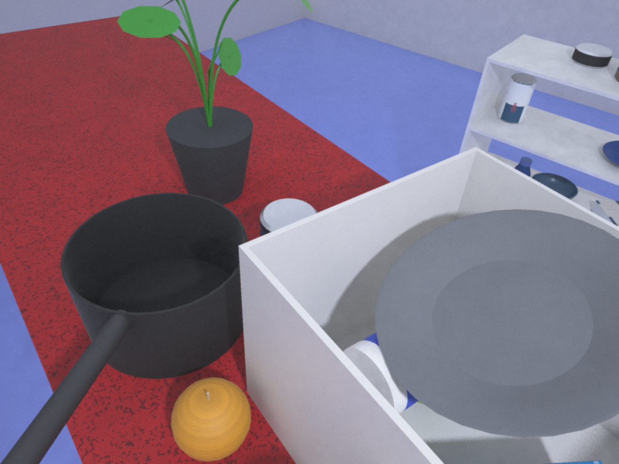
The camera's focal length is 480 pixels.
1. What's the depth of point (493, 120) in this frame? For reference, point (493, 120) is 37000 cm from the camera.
That 37000 cm doesn't fit this picture. I'd estimate 134.7 cm.
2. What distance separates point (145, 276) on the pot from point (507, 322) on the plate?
Approx. 46.3 cm.
